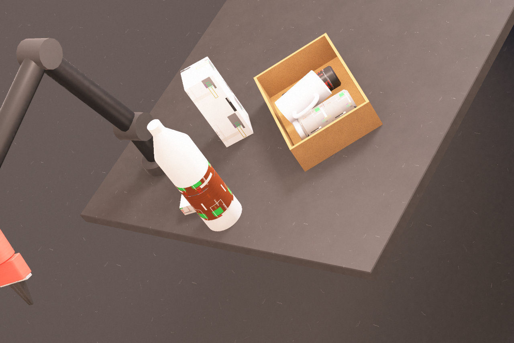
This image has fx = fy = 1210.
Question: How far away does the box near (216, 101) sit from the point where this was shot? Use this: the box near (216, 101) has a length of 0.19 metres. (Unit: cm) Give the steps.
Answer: True size ≈ 19.0 cm (your figure)
Endpoints: (190, 66), (242, 138)
Apparent size = √((242 - 190)² + (138 - 66)²) = 89 px
Depth = focal length · true size / apparent size = 1210 · 19.0 / 89 = 258.3 cm
